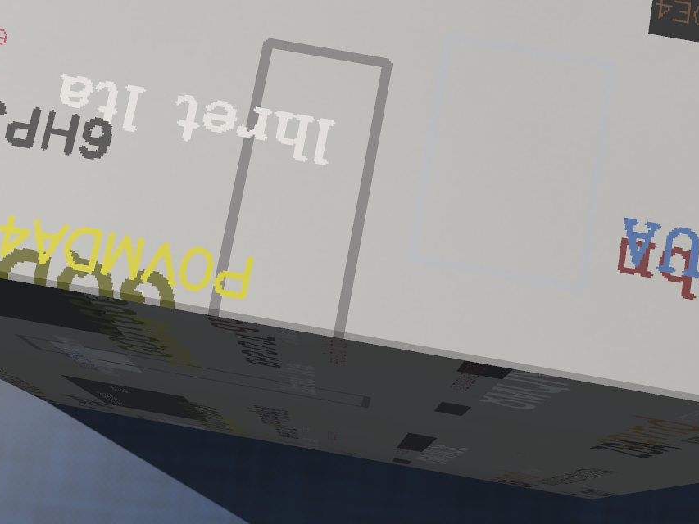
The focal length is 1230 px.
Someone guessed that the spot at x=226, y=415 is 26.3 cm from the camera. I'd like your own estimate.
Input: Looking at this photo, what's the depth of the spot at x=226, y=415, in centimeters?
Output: 31.5 cm or so.
